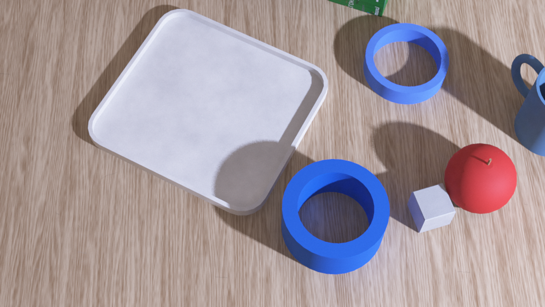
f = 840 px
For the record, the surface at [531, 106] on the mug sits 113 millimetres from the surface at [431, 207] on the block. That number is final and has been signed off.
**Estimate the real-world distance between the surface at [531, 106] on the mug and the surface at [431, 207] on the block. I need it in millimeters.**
113 millimetres

